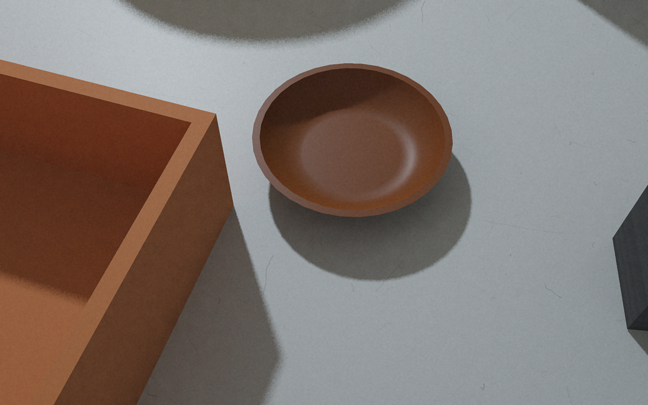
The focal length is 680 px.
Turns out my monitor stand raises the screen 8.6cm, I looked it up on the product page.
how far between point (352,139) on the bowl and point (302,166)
It comes to 2.5cm.
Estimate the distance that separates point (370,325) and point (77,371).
10.2cm or so.
